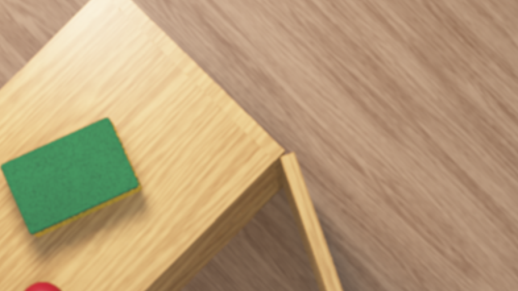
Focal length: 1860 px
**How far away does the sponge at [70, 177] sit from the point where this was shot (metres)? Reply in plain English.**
Approximately 1.69 m.

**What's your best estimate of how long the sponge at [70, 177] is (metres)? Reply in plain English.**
It measures roughly 0.11 m.

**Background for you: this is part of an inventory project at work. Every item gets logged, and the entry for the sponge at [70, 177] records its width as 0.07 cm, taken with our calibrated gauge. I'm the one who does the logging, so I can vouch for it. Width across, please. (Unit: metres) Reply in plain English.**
0.07 cm can't be right. It looks like about 0.07 m.

